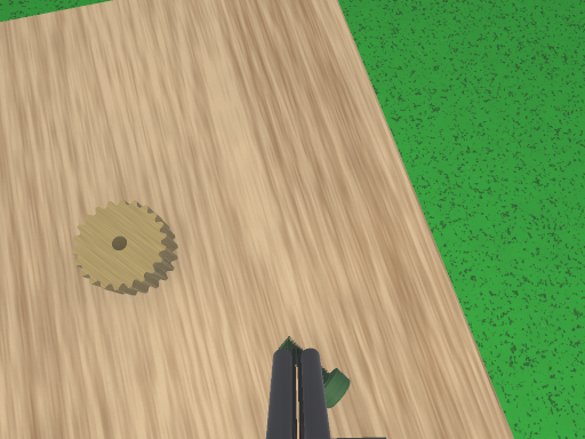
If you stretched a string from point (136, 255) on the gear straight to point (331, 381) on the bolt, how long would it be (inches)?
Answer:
3.8 inches
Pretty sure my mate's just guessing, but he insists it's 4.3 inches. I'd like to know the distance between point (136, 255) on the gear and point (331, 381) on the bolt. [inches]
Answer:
3.8 inches
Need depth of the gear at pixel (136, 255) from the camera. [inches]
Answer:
6.7 inches
